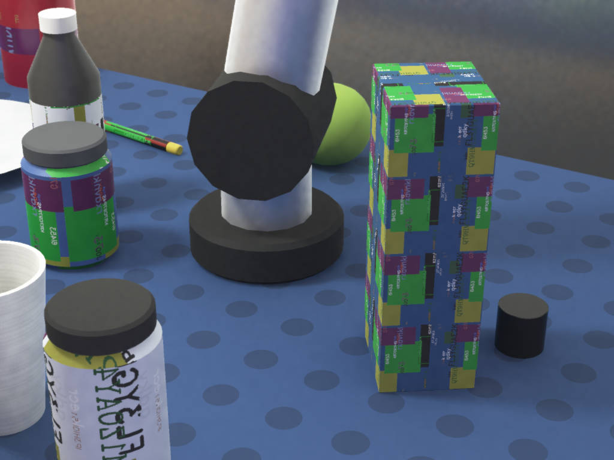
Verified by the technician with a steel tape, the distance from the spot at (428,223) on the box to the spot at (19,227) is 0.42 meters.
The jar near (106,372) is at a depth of 0.56 meters.
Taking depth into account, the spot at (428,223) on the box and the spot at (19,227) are 0.42 meters apart.
